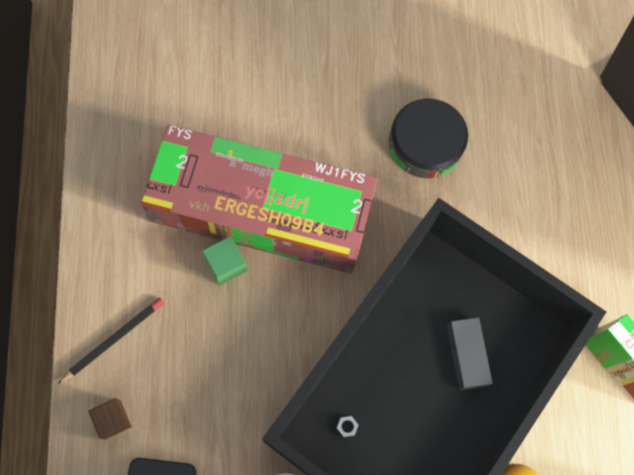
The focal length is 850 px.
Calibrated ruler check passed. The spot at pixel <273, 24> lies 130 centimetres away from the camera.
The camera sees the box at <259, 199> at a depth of 113.6 centimetres.
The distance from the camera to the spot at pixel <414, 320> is 117.2 centimetres.
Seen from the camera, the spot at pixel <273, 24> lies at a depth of 130 centimetres.
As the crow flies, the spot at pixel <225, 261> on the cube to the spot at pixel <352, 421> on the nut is 27.3 centimetres.
